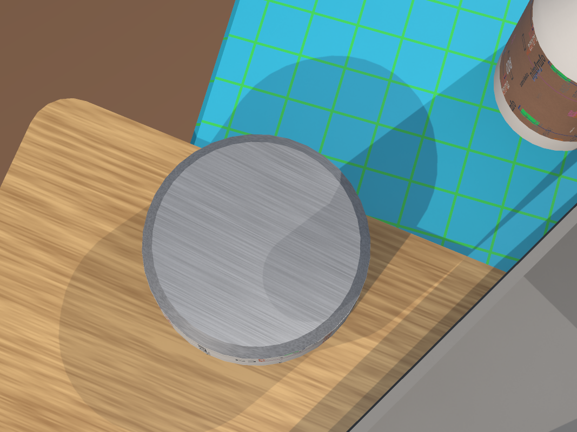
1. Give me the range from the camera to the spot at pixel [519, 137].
The distance from the camera to the spot at pixel [519, 137] is 22 inches.
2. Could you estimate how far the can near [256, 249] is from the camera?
The depth at the can near [256, 249] is 20 inches.
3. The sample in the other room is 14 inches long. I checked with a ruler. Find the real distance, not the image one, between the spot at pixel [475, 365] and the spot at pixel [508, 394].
In the real scene, the spot at pixel [475, 365] and the spot at pixel [508, 394] are separated by 0.7 inches, point to point.
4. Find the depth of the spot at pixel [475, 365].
The depth at the spot at pixel [475, 365] is 21 inches.
